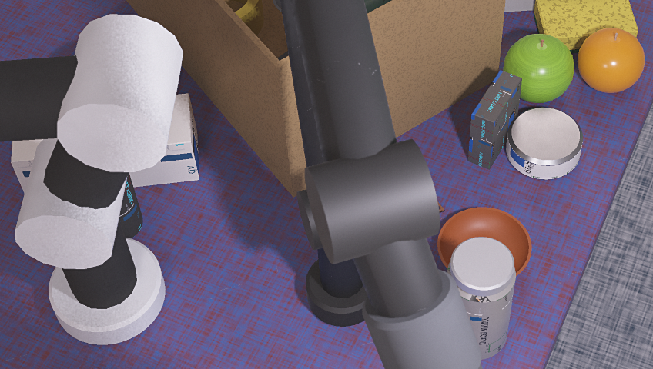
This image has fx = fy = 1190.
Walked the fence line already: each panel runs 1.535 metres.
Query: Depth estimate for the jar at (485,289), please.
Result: 1.109 metres
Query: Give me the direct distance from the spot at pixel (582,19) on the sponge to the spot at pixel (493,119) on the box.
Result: 0.243 metres
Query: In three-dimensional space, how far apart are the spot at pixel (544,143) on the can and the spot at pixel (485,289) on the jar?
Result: 0.289 metres
